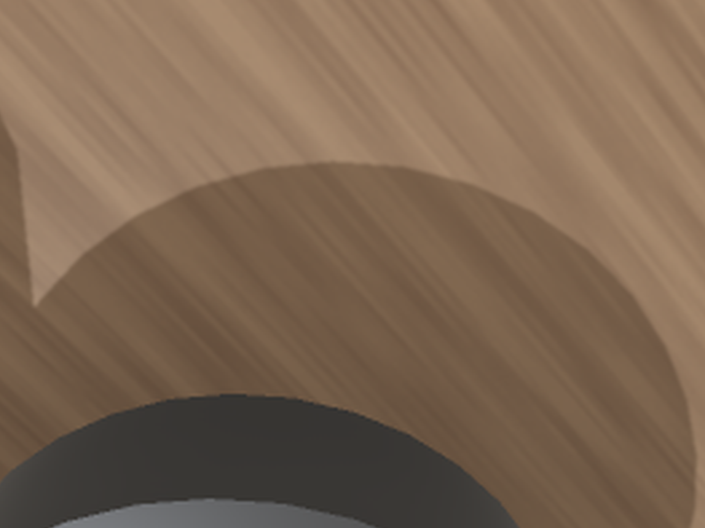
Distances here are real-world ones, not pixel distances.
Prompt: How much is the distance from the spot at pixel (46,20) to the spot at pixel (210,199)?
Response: 1.9 centimeters

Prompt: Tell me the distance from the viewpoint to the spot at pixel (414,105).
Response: 9.8 centimeters

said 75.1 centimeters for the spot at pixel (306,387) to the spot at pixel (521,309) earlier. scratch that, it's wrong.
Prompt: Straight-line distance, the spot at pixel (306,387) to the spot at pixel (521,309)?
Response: 2.1 centimeters

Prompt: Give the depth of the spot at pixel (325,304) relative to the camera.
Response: 10.3 centimeters

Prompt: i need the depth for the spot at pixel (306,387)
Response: 10.6 centimeters

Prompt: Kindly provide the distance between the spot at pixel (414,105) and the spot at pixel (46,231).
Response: 3.3 centimeters

